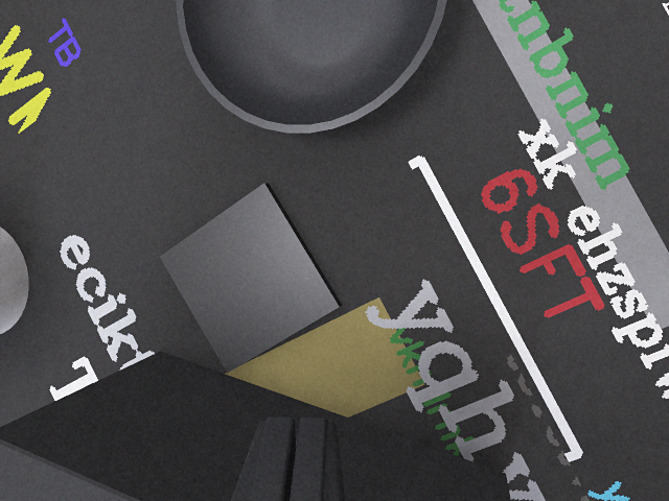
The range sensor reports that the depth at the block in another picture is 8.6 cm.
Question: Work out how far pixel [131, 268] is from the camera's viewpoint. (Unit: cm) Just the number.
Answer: 23.3

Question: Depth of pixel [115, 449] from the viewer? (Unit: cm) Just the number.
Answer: 15.3

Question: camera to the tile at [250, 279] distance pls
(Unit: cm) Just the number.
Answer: 21.2

